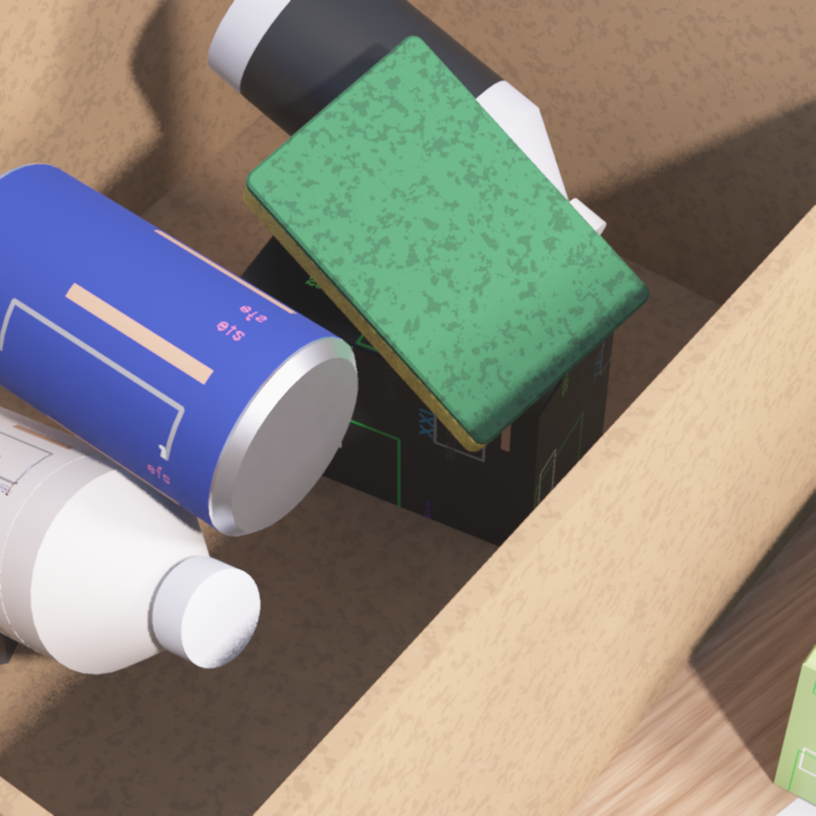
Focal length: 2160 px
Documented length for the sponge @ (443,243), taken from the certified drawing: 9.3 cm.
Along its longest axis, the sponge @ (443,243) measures 9.3 cm.
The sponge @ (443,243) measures 6.3 cm across.
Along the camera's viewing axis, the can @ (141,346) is 50.8 cm out.
